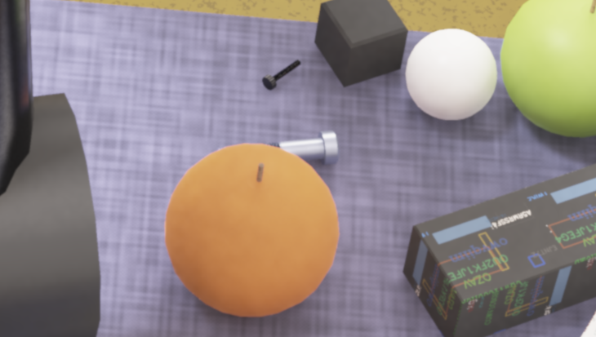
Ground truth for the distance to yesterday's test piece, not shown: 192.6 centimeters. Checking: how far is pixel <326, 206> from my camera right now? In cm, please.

115.5

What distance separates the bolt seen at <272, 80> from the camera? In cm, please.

126.4

